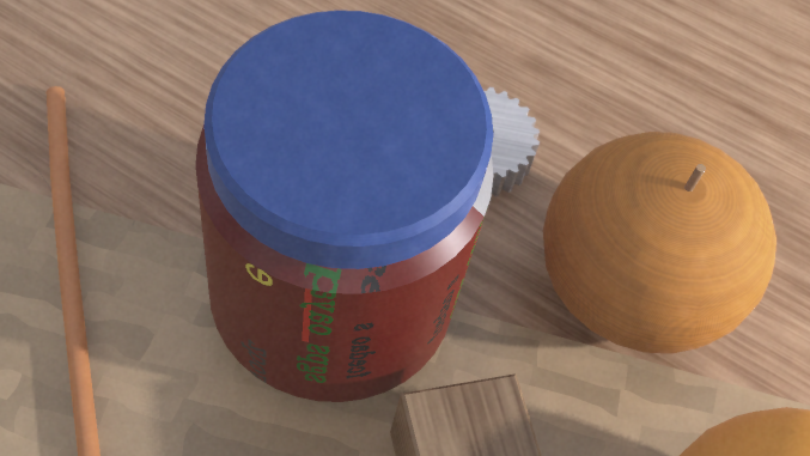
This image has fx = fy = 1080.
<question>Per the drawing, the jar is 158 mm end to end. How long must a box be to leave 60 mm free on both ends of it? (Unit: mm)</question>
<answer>Going by the figure you gave, it's 278 mm.</answer>
